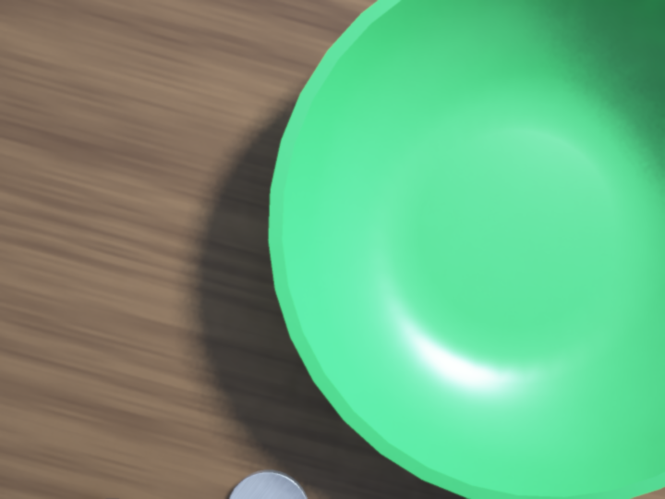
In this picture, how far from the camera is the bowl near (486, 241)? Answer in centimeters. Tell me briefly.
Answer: Approximately 13.6 cm.
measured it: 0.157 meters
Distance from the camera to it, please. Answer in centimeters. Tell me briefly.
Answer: The camera is 15.7 cm from the bowl near (486, 241).
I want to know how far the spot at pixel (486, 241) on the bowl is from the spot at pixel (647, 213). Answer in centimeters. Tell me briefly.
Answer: I get 5 cm.
